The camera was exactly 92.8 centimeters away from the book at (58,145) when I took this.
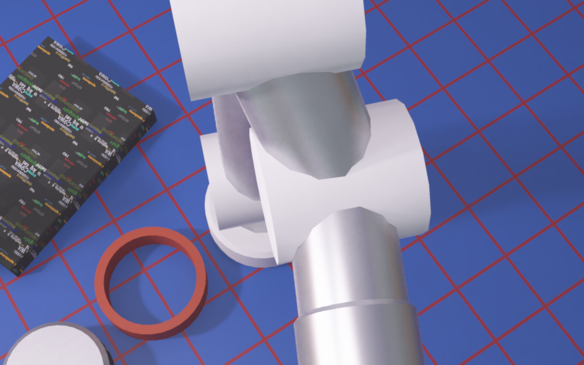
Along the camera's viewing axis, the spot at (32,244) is 88.8 centimeters out.
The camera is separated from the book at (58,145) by 92.8 centimeters.
